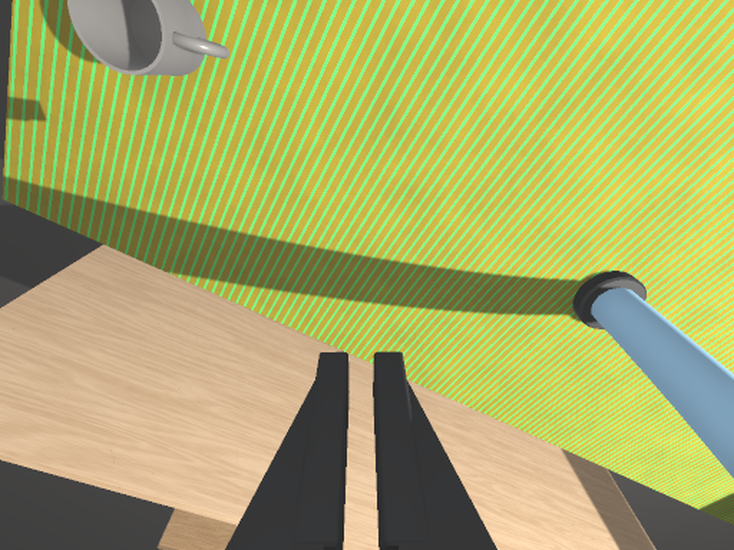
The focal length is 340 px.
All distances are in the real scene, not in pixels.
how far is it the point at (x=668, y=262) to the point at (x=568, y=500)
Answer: 787 mm
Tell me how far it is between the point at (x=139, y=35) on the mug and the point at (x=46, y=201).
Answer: 249 mm
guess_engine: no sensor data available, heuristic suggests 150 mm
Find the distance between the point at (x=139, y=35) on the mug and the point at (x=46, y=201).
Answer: 249 mm
